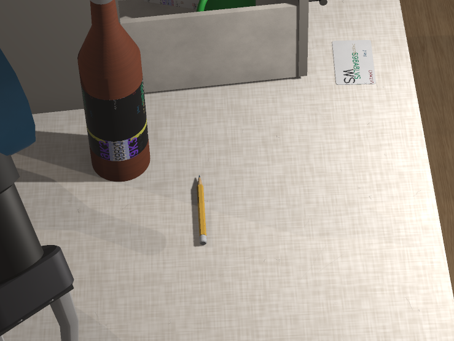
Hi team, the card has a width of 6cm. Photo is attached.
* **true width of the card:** 6cm
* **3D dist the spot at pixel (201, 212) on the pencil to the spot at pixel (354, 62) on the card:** 37cm
